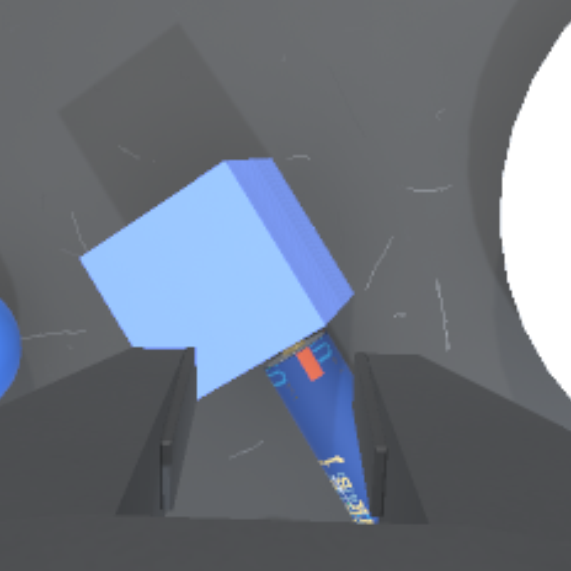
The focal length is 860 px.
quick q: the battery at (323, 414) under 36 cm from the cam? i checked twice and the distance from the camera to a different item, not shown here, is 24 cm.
Yes
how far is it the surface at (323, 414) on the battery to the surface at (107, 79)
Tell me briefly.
Straight-line distance, the surface at (323, 414) on the battery to the surface at (107, 79): 12 cm.
